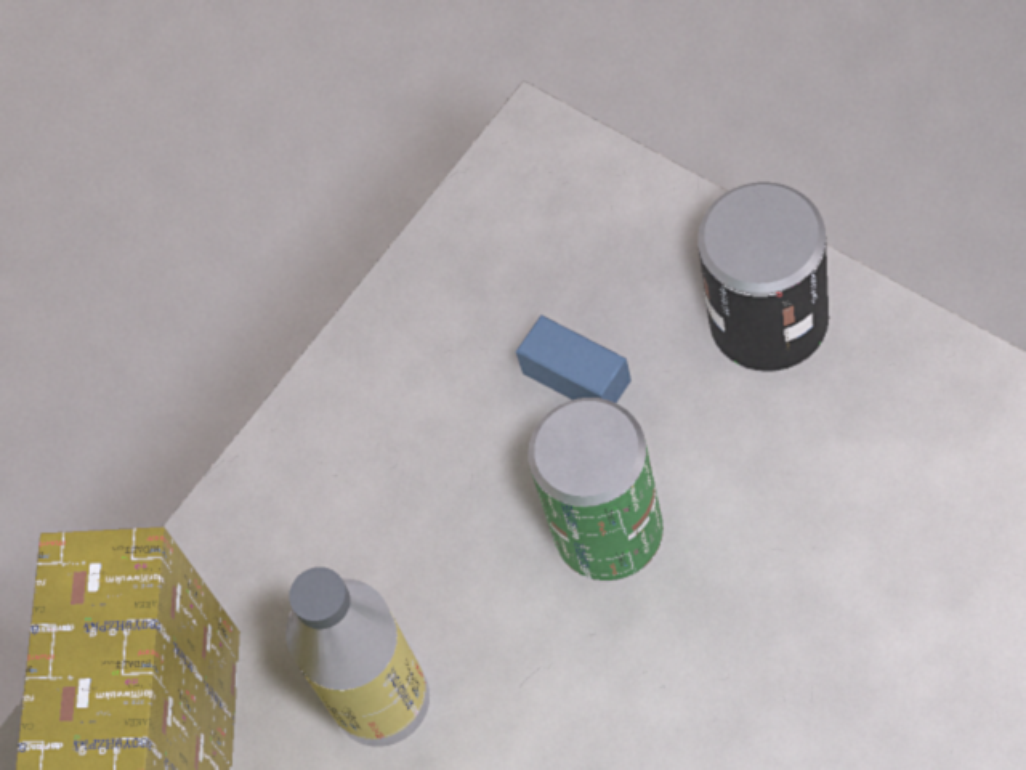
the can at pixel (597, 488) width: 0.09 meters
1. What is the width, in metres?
0.09 meters
